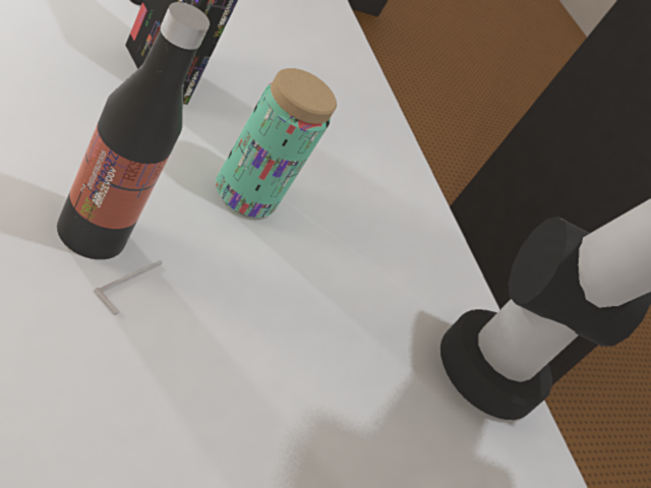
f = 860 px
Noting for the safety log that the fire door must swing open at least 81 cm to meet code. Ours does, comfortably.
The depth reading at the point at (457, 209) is 267 cm.
